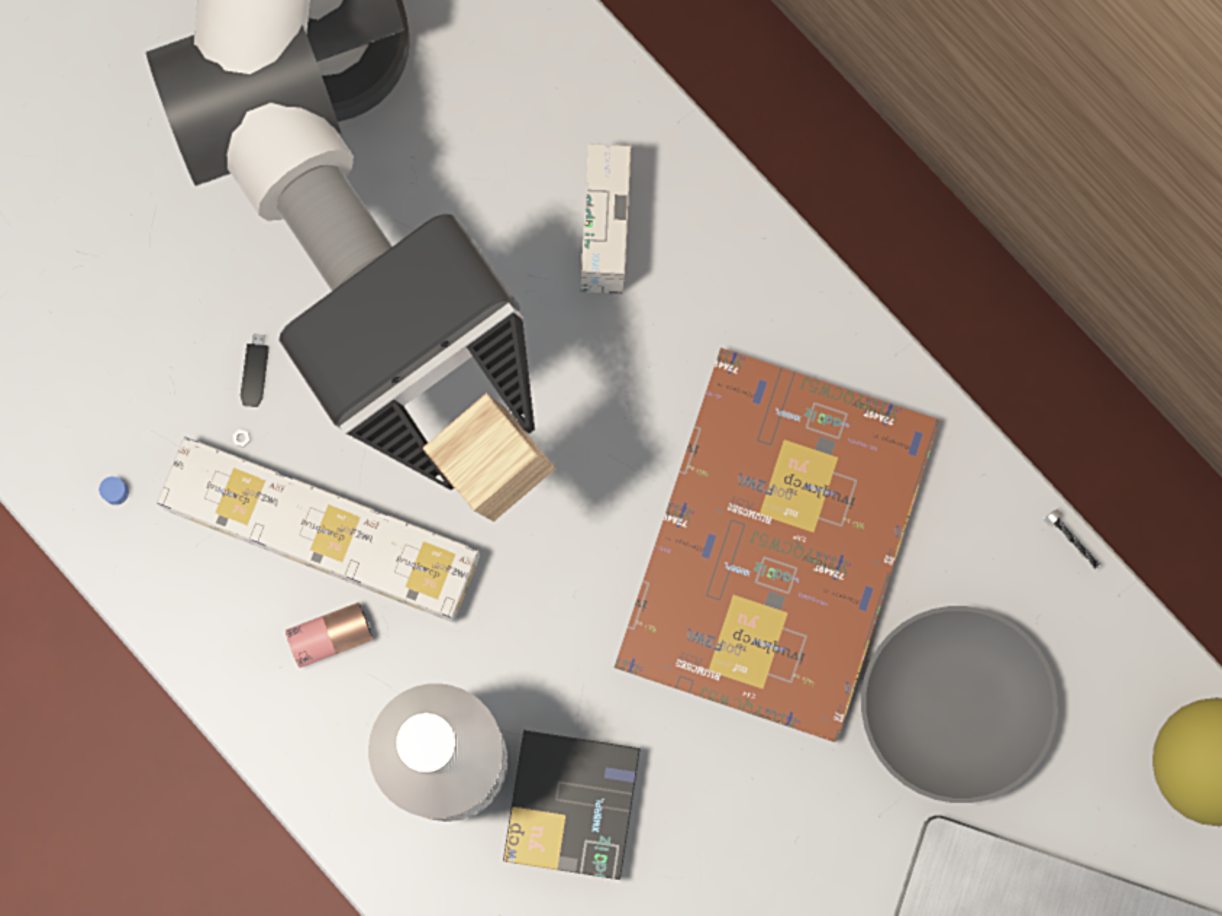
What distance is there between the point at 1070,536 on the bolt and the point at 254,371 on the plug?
1.7 ft
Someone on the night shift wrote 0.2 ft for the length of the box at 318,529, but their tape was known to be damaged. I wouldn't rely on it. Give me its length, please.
0.7 ft
